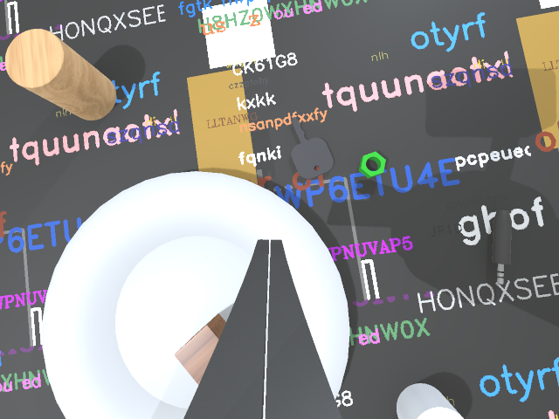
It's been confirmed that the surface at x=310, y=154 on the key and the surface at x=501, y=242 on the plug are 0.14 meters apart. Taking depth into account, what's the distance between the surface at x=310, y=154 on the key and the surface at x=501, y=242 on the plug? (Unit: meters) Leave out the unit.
0.14
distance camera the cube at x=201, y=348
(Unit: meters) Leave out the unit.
0.182
